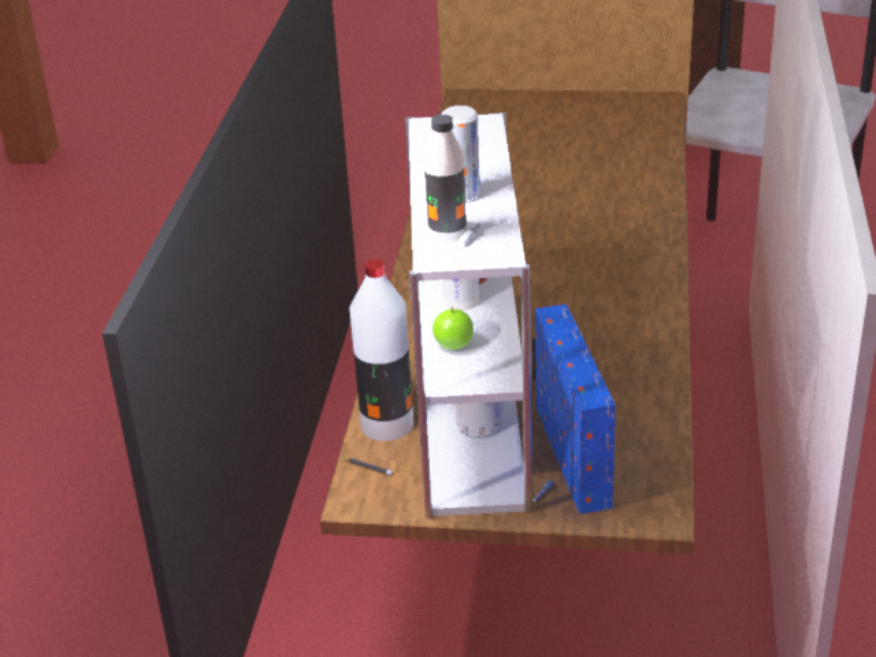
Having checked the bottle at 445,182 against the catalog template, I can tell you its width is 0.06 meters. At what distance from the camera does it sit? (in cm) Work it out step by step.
Physical span = 6.0 cm (given)
Edges: (424, 179), (464, 177)
Span in pixels = sqrt((464 - 424)^2 + (179 - 177)^2) = 40 px
Focal length ≈ 1460 px
Depth = focal length * physical span / span in pixels = 1460 * 6.0 / 40 = 219.0 cm
